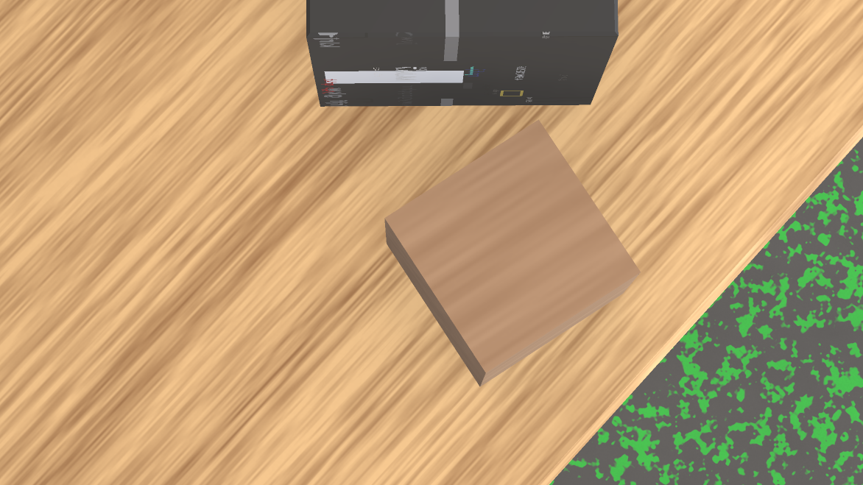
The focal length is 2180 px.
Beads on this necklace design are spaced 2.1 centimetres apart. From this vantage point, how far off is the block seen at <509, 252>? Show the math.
Physical size: about 4.6 cm
Opposite edges: (427, 305), (591, 198)
Size in the image = sqrt((591 - 427)^2 + (305 - 198)^2) = 196 px
Depth = focal length * physical size / size in the image = 2180 * 4.6 / 196 = 51.2 cm
